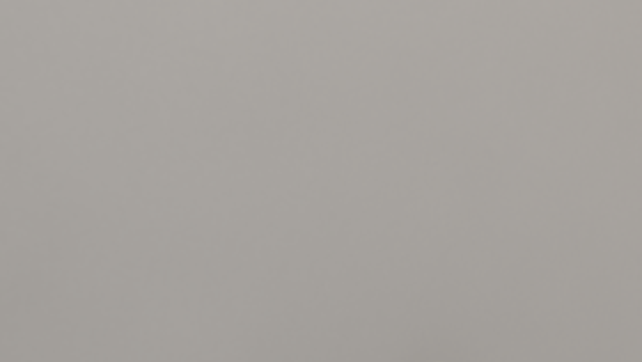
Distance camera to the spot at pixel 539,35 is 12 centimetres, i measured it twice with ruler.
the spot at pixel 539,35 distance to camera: 12 centimetres
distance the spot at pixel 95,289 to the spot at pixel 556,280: 6.1 centimetres
